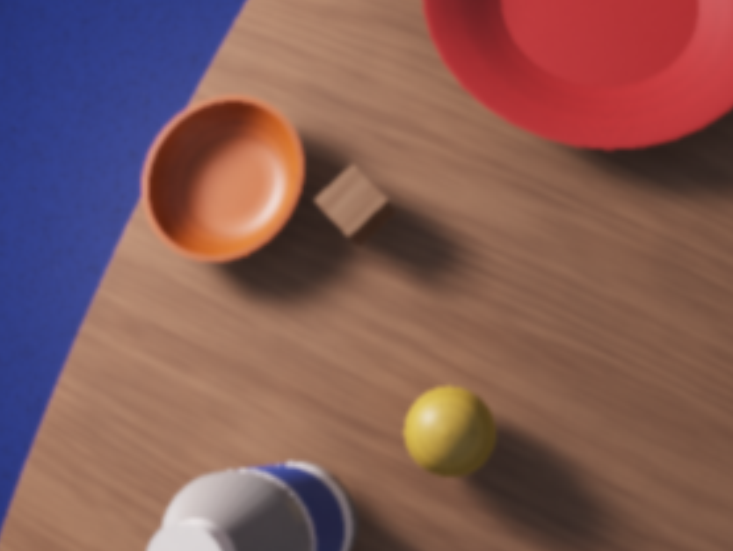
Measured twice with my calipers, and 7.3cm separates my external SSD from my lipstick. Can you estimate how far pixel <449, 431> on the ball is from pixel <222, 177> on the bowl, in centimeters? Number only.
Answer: 18.9
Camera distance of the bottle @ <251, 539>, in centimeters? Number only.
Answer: 30.7
